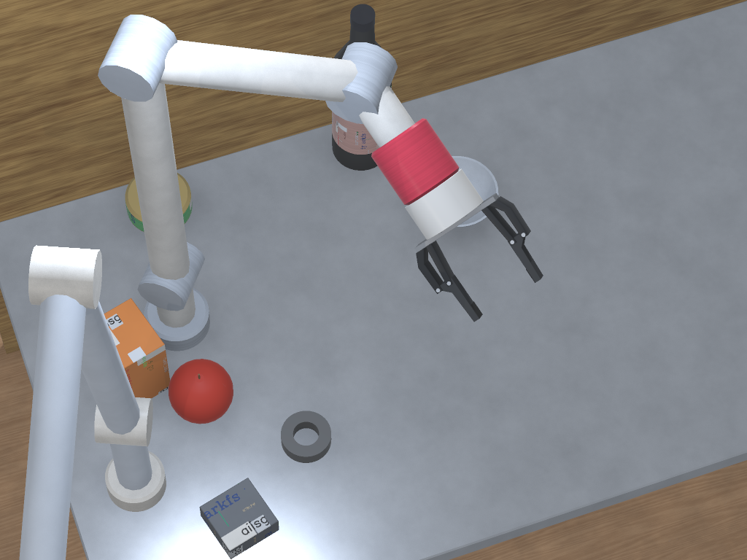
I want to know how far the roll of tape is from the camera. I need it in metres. The range from the camera to the roll of tape is 2.77 m.
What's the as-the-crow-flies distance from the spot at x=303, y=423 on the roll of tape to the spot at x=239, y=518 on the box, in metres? The direct distance between the spot at x=303, y=423 on the roll of tape and the spot at x=239, y=518 on the box works out to 0.15 m.
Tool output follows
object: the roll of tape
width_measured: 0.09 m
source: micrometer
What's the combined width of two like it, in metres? That would be 0.18 m.
